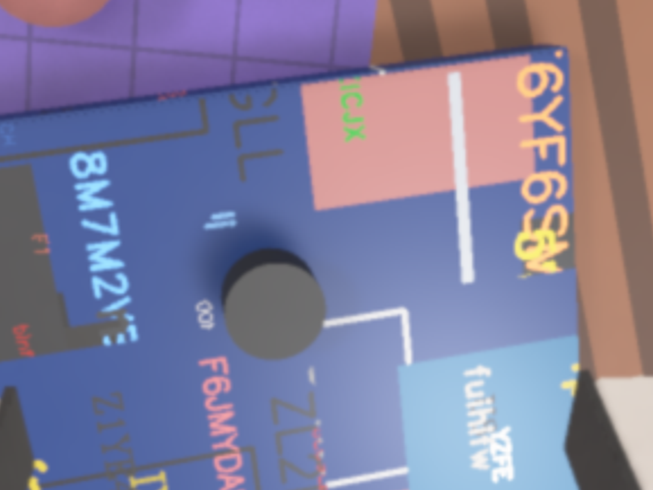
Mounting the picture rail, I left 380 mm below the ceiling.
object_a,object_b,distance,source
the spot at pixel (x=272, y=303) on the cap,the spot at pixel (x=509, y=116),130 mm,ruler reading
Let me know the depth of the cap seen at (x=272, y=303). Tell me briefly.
362 mm from the camera.
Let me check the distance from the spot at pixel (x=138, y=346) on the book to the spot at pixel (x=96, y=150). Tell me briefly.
Straight line: 87 mm.
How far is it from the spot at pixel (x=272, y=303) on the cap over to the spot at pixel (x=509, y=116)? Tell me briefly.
Based on your figure, 130 mm.
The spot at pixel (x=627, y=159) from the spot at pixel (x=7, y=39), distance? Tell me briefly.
285 mm
